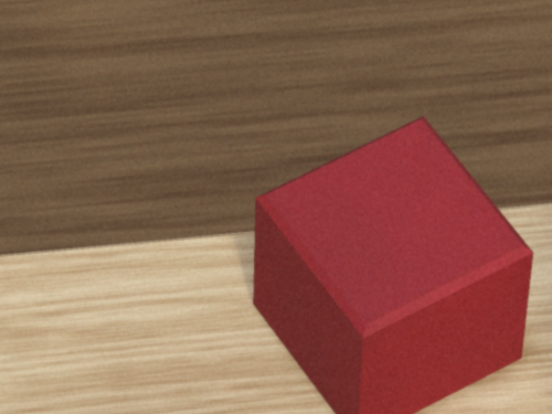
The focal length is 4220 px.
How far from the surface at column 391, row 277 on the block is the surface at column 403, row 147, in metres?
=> 0.03 metres
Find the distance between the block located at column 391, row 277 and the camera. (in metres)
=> 0.762 metres
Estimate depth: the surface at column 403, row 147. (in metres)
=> 0.78 metres
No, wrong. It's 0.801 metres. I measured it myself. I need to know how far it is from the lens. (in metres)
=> 0.801 metres
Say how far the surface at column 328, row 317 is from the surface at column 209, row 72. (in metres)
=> 0.949 metres
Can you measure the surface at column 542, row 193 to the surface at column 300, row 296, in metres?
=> 0.909 metres
